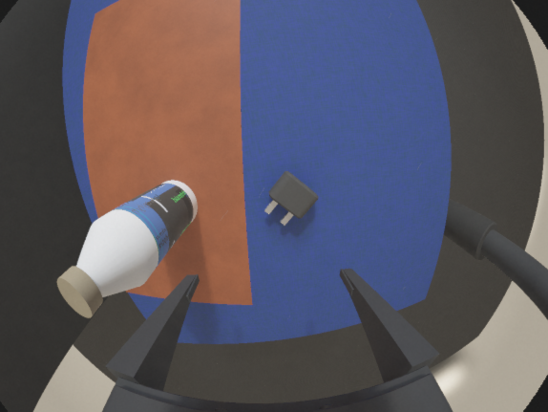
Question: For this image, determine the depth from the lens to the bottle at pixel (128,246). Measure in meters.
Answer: Maybe 0.104 m.

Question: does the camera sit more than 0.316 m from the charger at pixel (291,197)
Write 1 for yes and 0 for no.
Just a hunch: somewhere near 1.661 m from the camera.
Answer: 0

